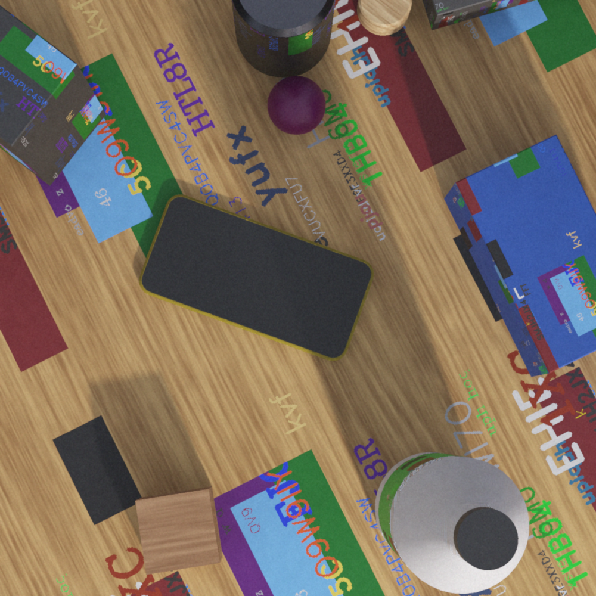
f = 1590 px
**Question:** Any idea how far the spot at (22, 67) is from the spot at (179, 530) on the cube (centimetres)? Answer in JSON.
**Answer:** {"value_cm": 31.1}

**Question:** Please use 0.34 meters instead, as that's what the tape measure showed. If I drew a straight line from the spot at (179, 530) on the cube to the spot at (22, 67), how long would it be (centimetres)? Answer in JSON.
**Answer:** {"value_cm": 34}

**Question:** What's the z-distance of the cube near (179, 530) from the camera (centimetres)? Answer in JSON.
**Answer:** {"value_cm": 112}

